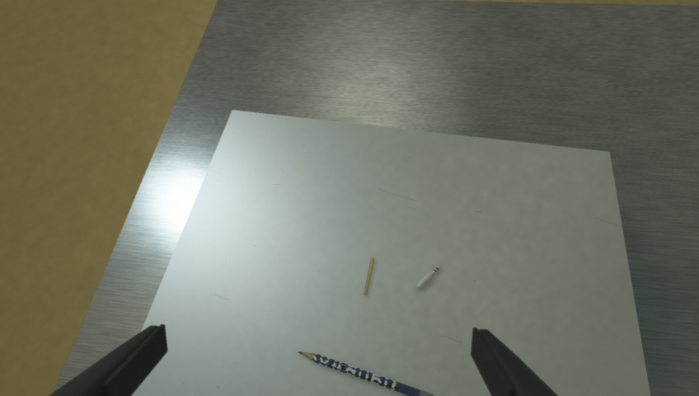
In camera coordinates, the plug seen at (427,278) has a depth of 406 mm.
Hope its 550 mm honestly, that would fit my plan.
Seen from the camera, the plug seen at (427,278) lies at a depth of 406 mm.
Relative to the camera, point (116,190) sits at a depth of 1488 mm.
